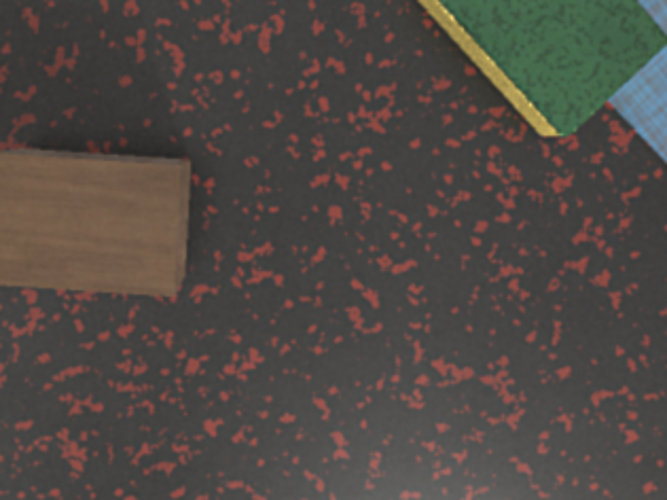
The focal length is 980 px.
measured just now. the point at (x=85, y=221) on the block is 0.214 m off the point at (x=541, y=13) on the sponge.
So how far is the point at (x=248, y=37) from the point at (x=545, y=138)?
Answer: 0.149 m
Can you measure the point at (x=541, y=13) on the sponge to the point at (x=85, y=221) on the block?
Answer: 0.214 m
